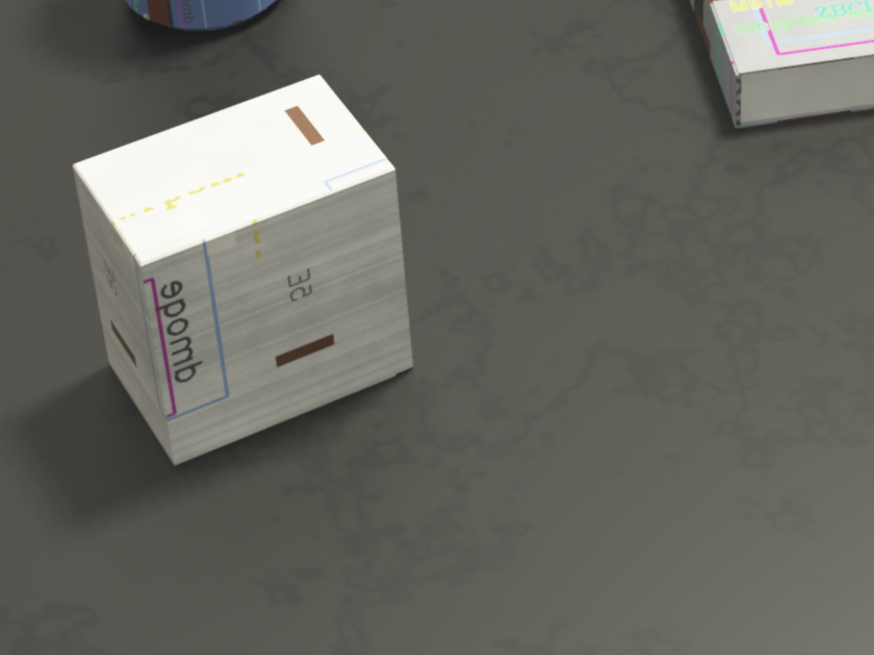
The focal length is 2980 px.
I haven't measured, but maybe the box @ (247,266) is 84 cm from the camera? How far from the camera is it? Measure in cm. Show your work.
Physical size ≈ 11.8 cm
Edge pixels: (102, 322), (398, 214)
Size in the image = sqrt((398 - 102)^2 + (322 - 214)^2) = 315 px
Distance = focal length * physical size / size in the image = 2980 * 11.8 / 315 = 111.6 cm
